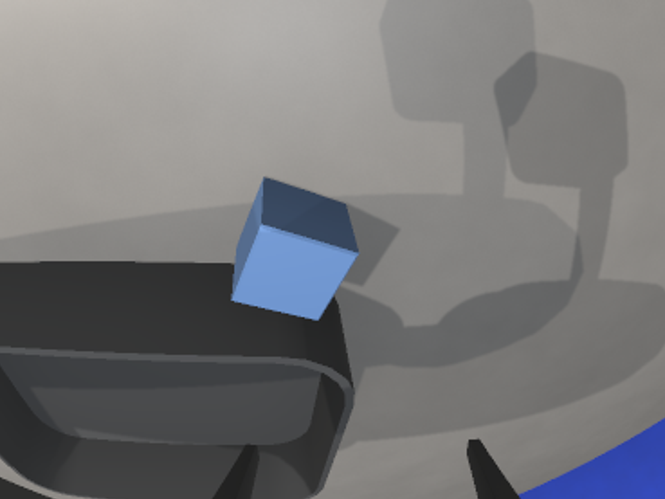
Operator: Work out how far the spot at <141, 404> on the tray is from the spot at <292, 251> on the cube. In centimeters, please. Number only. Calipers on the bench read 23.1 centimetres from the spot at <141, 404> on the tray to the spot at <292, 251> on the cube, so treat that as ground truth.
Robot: 23.1
